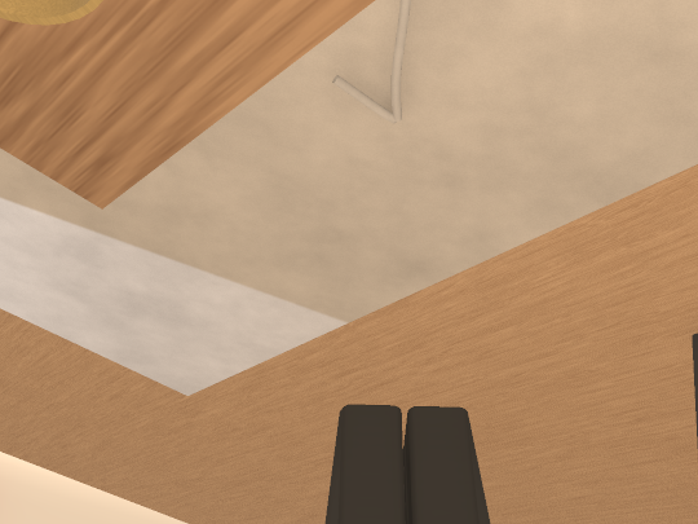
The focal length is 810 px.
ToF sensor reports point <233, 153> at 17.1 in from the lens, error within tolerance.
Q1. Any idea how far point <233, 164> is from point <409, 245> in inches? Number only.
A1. 4.4

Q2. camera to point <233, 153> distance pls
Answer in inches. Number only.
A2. 17.1

